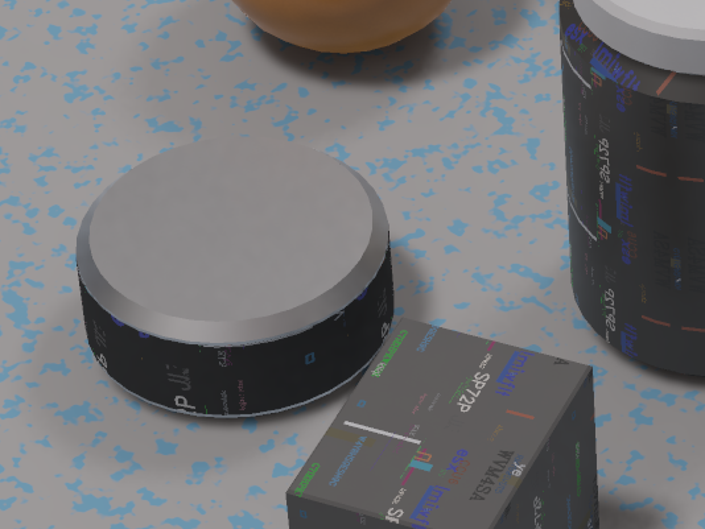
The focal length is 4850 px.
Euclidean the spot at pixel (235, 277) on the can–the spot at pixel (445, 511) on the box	5.2 in
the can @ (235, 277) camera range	51.1 in
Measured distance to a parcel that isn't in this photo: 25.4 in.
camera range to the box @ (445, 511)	46.8 in
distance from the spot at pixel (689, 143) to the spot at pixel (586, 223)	2.2 in
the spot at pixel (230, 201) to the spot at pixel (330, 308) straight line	2 in
